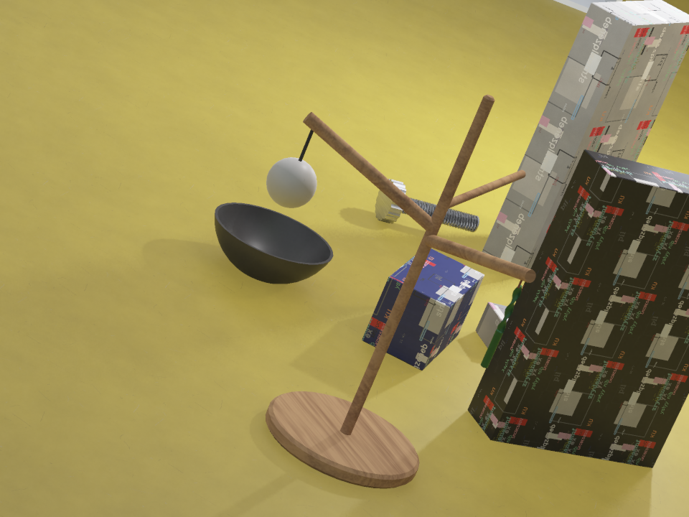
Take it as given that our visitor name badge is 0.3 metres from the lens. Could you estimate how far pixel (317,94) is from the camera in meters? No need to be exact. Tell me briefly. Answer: It's about 3.1 metres away.
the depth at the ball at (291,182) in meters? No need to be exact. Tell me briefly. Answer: It's 2.1 metres away.
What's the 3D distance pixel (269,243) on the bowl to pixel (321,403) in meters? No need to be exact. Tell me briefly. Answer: About 0.3 metres apart.
